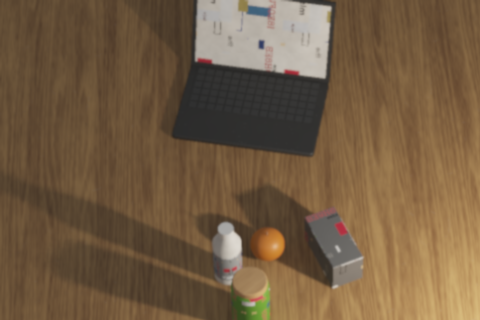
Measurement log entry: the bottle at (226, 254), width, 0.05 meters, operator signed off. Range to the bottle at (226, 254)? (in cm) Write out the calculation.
Real size ≈ 5.0 cm (your figure)
Opposite edges: (214, 254), (241, 253)
Size in the image = √((241 - 214)² + (254 - 253)²) = 27 px
Focal length ≈ 1830 px
Distance = focal length · real size / size in the image = 1830 · 5.0 / 27 = 338.9 cm
